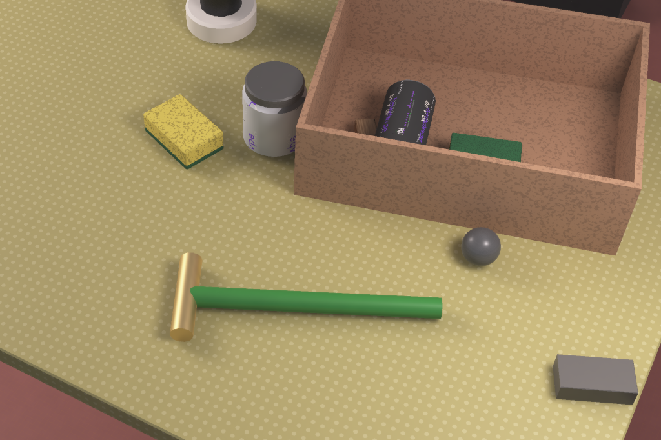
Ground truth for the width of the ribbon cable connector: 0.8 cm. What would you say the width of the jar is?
approximately 7.2 cm

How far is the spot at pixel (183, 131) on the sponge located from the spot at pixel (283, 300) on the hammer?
approximately 29.6 cm

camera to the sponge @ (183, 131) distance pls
approximately 143.9 cm

